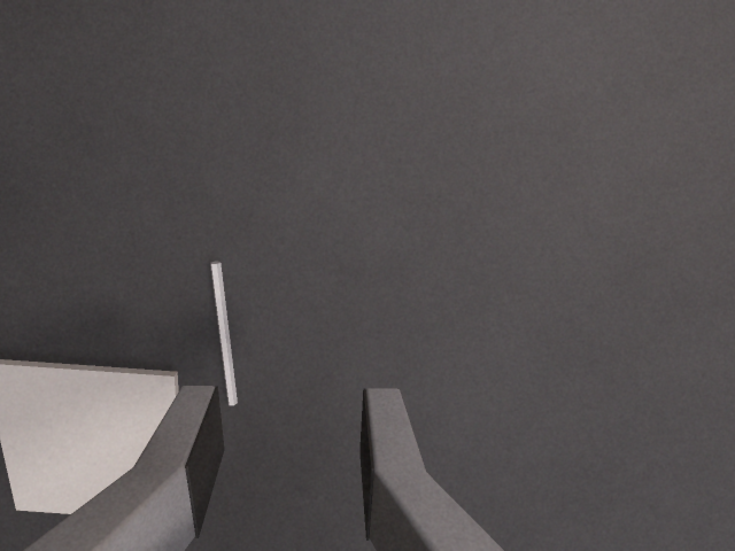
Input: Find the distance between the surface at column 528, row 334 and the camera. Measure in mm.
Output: The distance between the lens and the surface at column 528, row 334 is 233 mm.
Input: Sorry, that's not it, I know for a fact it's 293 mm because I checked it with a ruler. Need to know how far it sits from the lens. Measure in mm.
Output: Along the camera's viewing axis, the surface at column 528, row 334 is 293 mm out.
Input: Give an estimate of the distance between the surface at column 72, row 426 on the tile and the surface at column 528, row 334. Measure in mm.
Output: As the crow flies, the surface at column 72, row 426 on the tile to the surface at column 528, row 334 is 313 mm.
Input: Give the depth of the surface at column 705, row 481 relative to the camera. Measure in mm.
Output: Measured from the camera, the surface at column 705, row 481 is 339 mm away.
